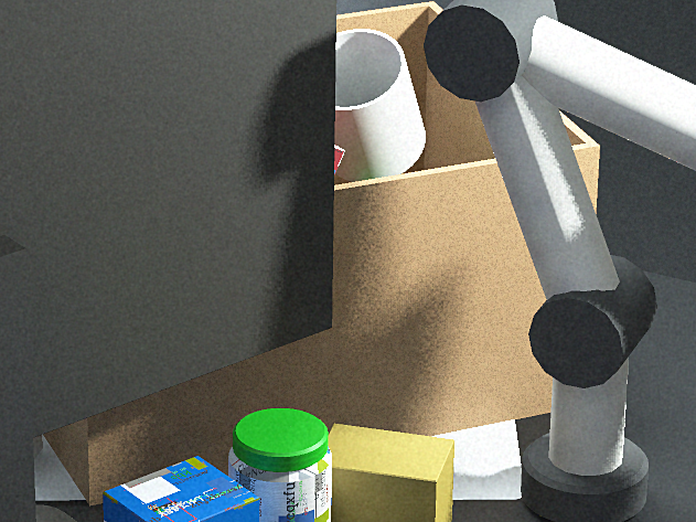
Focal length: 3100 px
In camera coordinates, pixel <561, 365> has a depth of 2.17 m.
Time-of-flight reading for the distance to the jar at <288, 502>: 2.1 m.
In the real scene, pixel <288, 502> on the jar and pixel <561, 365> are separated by 0.23 m, point to point.
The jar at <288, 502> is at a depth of 2.1 m.
